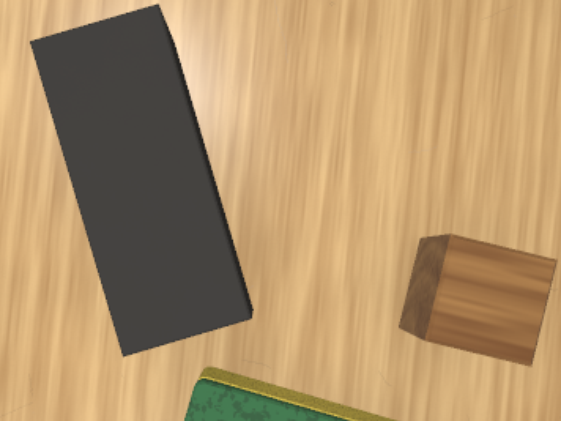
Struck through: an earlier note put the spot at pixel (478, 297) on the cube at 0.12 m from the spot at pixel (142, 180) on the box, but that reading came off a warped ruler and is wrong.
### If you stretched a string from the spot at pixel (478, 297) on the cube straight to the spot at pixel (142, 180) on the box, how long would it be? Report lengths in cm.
Roughly 13.3cm.

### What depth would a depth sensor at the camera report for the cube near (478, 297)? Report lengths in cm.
Maybe 19.7cm.

